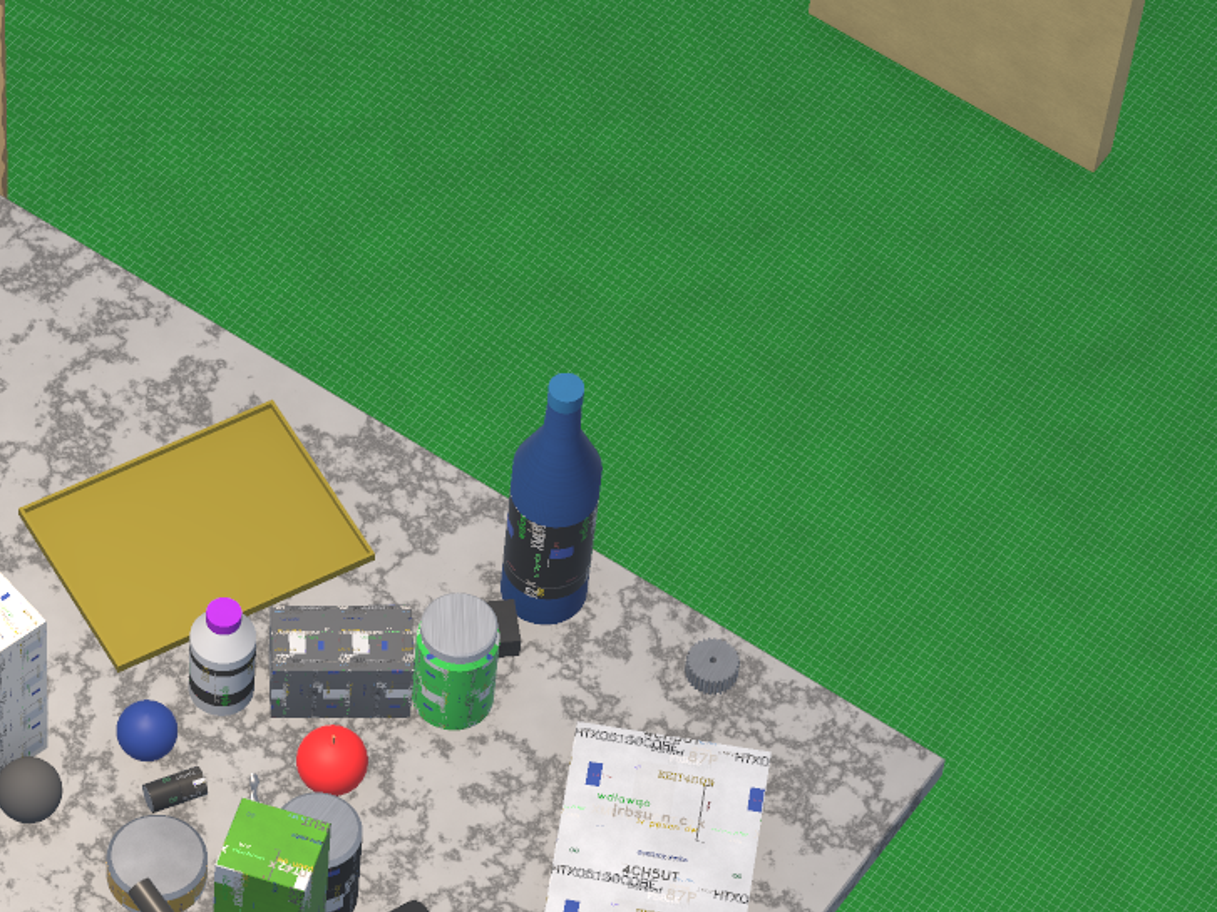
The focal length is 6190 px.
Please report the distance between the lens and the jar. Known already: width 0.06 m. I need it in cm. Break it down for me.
Actual span: about 6.0 cm, as given
Endpoints: (416, 657), (496, 665)
Span in the image = sqrt((496 - 416)^2 + (665 - 657)^2) = 80 px
Depth = focal length * actual span / span in the image = 6190 * 6.0 / 80 = 464.2 cm
